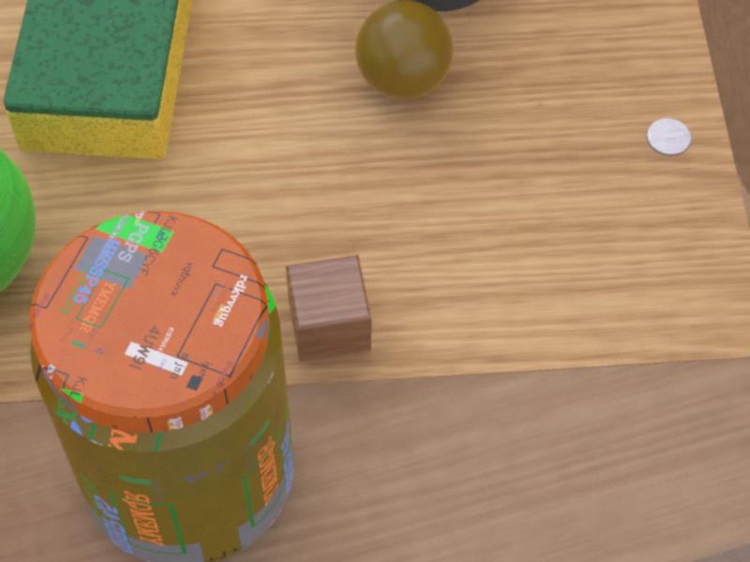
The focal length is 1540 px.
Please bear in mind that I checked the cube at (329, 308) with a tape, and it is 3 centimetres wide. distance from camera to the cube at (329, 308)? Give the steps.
True size ≈ 3.0 cm (from the question)
Edge pixels: (290, 314), (367, 302)
Size in the image = sqrt((367 - 290)^2 + (314 - 302)^2) = 78 px
Depth = focal length * true size / size in the image = 1540 * 3.0 / 78 = 59.2 cm
